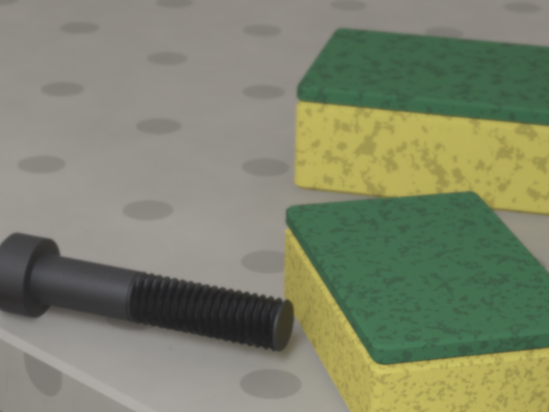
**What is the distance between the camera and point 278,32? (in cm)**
Roughly 82.1 cm.

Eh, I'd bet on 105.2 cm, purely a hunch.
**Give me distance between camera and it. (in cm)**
I'd say 82.1 cm.

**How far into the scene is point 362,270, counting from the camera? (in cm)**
Depth: 51.5 cm.

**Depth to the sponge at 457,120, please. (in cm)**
I'd say 62.7 cm.

